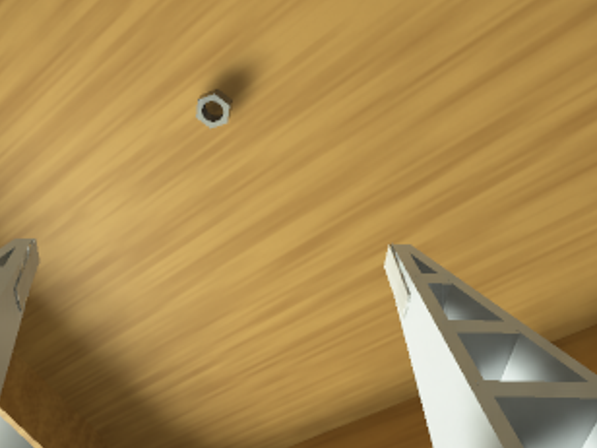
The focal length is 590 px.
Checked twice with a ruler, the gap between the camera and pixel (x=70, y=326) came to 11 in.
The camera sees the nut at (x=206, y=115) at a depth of 8.4 in.
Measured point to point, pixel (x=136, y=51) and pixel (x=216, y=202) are 2.7 in apart.
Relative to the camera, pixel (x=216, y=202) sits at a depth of 9.3 in.
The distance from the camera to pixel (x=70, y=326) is 11 in.
